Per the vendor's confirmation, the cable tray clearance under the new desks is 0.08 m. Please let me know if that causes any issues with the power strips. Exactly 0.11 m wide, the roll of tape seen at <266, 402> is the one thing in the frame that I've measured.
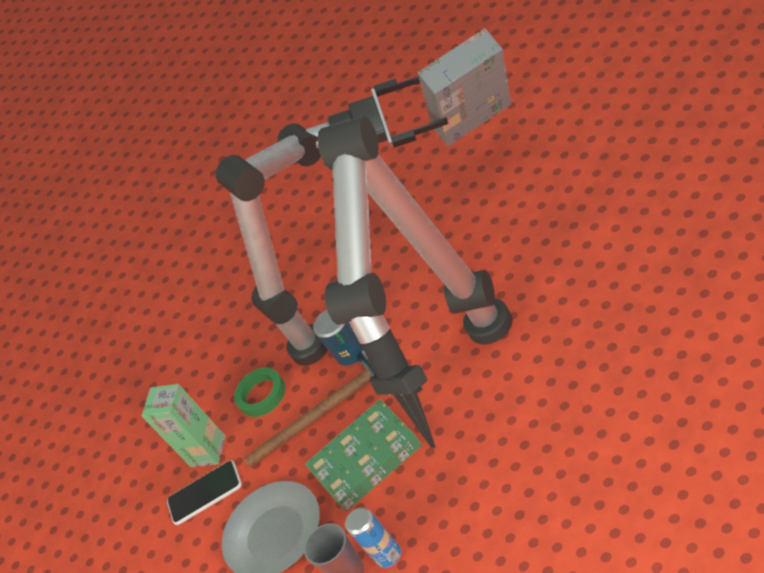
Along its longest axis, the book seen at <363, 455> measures 0.19 m.
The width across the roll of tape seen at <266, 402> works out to 0.11 m.
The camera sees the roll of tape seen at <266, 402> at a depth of 3.12 m.
